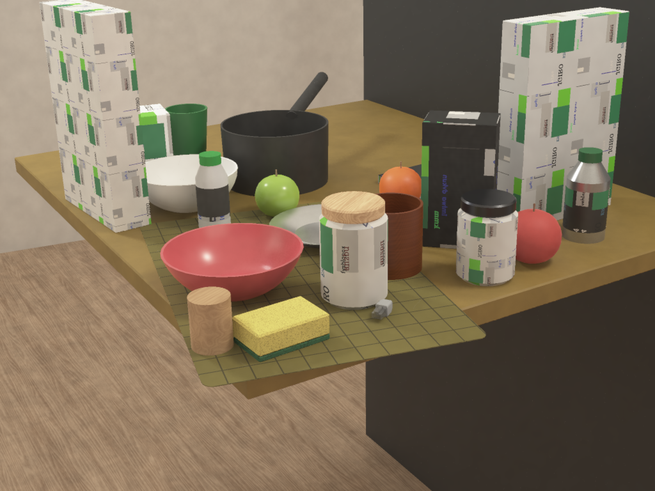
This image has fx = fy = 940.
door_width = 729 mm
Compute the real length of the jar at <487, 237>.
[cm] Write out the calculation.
Distance from the camera: about 111.1 cm
Edges: (485, 286), (488, 189)
Span in the image = sqrt((488 - 485)^2 + (286 - 189)^2) = 97 px
Actual span = distance from the camera * span in the image / focal length = 111.1 * 97 / 940 = 11.5 cm
